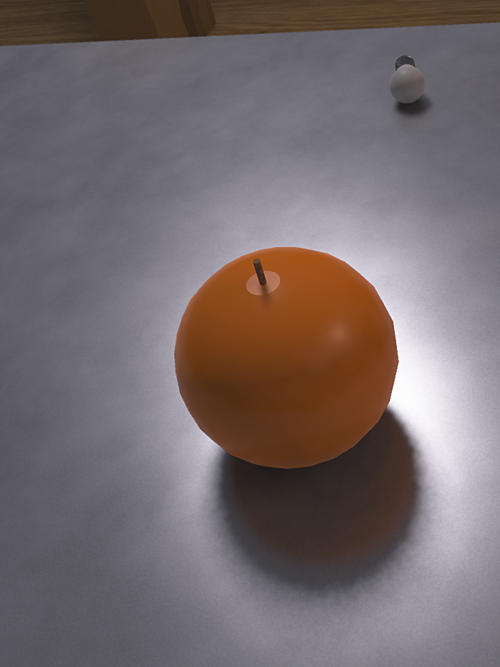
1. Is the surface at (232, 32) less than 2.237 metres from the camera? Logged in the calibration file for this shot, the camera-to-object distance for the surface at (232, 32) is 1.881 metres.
yes
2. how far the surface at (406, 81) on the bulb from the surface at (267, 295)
roughly 0.197 metres
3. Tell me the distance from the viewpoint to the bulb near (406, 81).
roughly 0.365 metres
